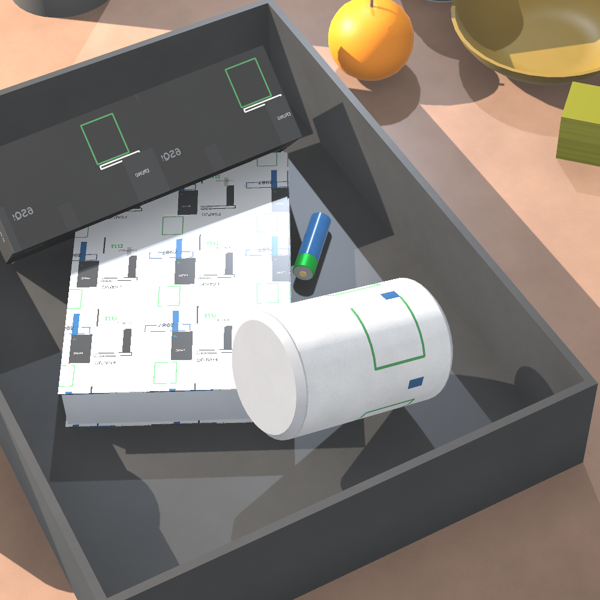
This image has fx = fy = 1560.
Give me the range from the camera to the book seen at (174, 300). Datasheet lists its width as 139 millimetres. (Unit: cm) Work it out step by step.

Physical size ≈ 13.9 cm (given)
Endpoints: (69, 292), (291, 287)
Apparent size = sqrt((291 - 69)^2 + (292 - 287)^2) = 222 px
Distance from the camera = focal length * physical size / apparent size = 1560 * 13.9 / 222 = 97.7 cm
